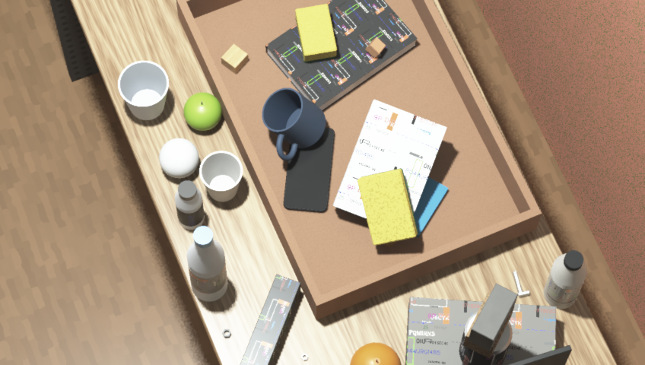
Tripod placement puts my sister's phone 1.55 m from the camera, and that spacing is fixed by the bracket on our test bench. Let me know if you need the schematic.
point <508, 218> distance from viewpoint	3.08 m
